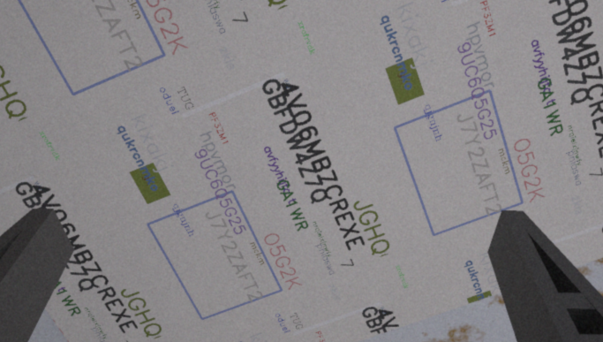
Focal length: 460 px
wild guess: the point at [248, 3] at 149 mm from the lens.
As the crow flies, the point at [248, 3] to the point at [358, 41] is 42 mm.
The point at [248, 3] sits 162 mm from the camera.
